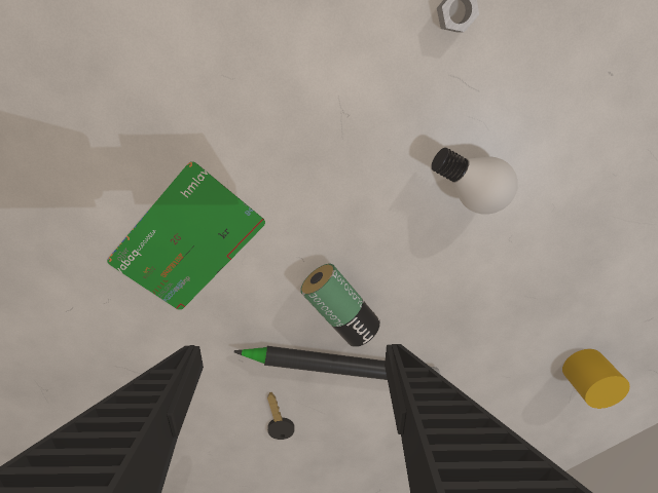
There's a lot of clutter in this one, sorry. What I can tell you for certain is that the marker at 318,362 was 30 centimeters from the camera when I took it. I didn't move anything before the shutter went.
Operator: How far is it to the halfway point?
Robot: Going by the figure you gave, it's 15 centimeters.
